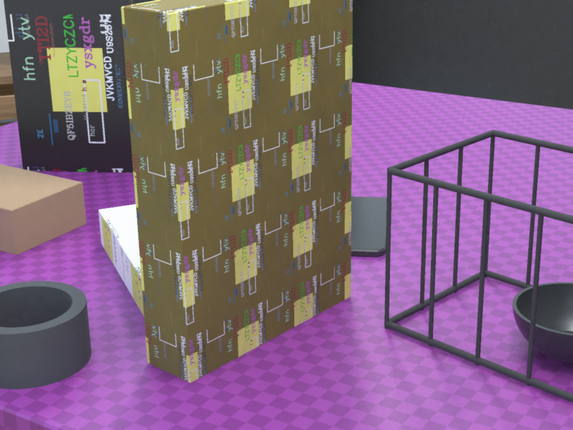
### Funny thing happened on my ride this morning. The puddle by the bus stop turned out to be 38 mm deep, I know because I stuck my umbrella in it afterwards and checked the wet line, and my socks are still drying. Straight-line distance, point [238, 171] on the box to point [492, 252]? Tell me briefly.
Approximately 355 mm.

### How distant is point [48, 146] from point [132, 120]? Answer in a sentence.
The distance is about 572 mm.

